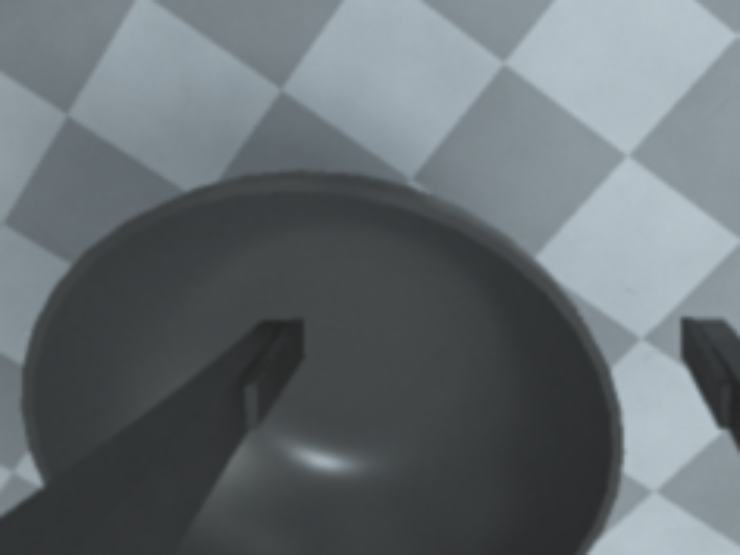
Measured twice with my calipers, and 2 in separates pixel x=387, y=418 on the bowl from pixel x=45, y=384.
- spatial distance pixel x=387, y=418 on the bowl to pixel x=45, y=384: 2 in
